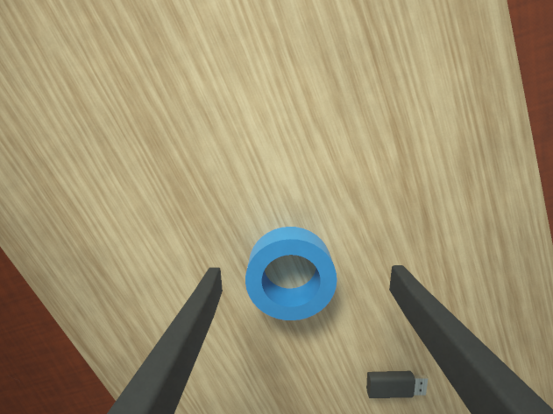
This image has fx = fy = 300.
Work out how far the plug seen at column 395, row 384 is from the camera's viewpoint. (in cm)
19.3 cm.
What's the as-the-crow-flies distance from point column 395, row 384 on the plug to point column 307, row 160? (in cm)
15.8 cm.
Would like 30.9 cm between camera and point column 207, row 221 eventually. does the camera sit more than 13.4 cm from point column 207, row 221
Yes.
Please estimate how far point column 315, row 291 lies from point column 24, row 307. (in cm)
18.7 cm.
